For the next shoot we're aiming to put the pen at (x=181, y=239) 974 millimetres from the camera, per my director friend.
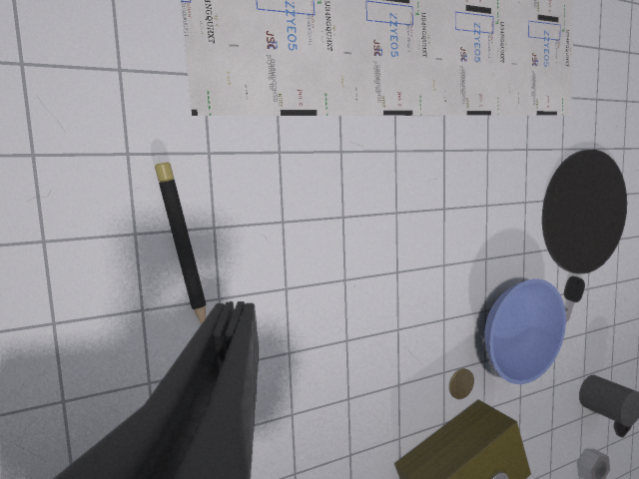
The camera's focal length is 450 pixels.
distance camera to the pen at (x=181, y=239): 230 millimetres
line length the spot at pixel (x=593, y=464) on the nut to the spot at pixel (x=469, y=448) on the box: 181 millimetres
